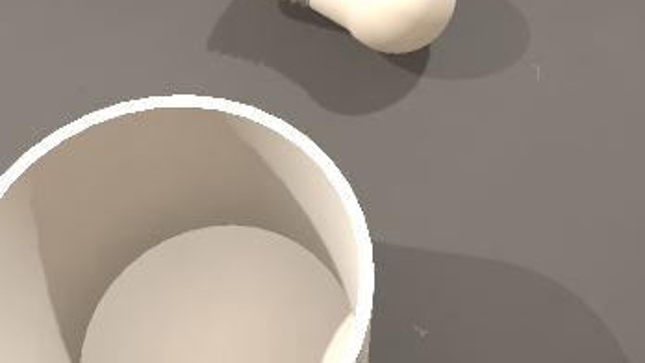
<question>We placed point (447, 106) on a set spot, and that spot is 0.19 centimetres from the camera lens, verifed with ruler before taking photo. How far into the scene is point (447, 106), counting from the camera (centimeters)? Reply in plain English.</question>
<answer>Roughly 27.6 centimetres. The 0.19 centimetres figure must have the wrong number or unit.</answer>
